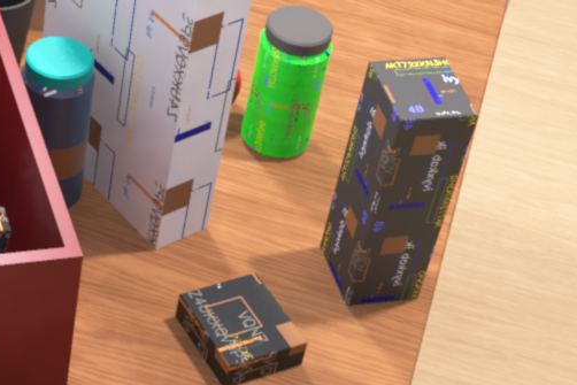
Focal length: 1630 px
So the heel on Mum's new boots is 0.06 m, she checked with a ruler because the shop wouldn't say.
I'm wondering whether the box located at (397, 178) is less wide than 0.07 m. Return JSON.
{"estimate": false}
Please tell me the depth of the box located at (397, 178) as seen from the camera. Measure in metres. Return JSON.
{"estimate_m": 1.29}
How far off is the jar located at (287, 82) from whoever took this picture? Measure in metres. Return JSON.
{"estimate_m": 1.44}
